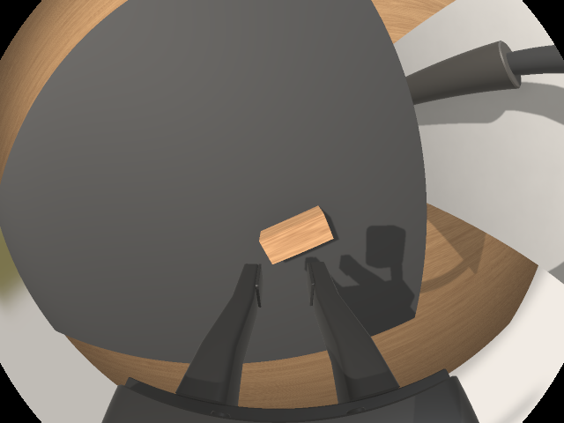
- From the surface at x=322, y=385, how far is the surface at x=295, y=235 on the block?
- around 220.4 centimeters
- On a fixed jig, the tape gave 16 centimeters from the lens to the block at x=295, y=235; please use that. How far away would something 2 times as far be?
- 32 centimeters
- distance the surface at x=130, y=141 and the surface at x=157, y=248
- around 11.5 centimeters
